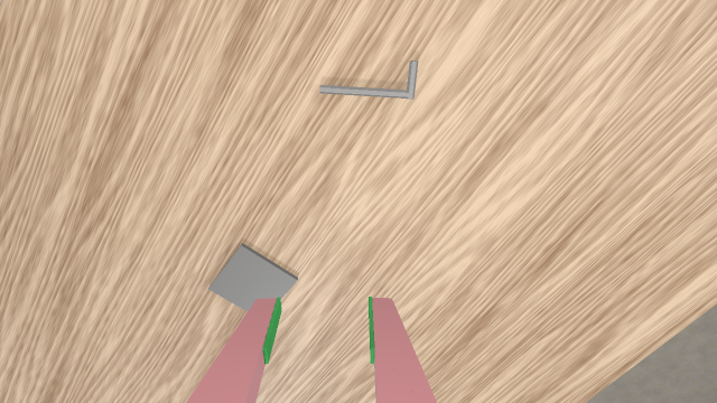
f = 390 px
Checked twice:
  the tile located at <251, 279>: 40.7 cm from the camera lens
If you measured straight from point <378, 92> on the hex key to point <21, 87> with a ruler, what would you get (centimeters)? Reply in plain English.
I get 30.5 cm.
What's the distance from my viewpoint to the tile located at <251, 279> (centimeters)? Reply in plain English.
The depth is 40.7 cm.
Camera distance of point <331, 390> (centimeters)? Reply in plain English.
Depth: 47.9 cm.
